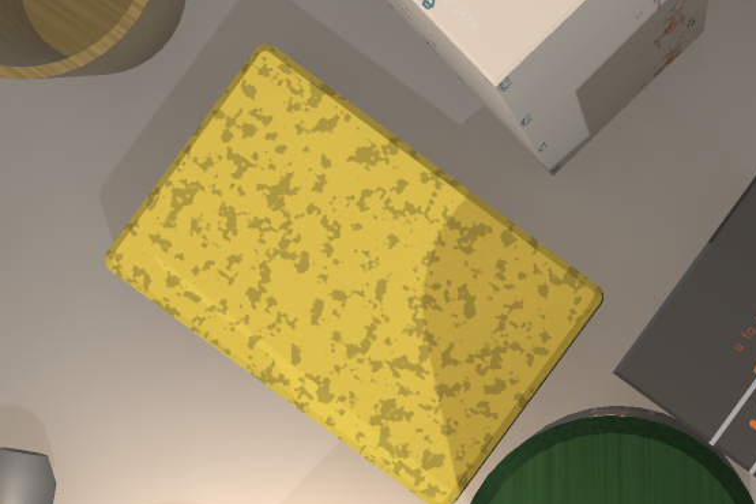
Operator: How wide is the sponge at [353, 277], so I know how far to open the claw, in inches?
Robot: Roughly 2.8 in.
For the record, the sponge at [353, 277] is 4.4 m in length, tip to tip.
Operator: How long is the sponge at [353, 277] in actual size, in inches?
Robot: It looks closer to 4.4 in, so I'd double-check that 4.4 m.
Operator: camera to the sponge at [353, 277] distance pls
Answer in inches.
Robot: Roughly 31.1 in.
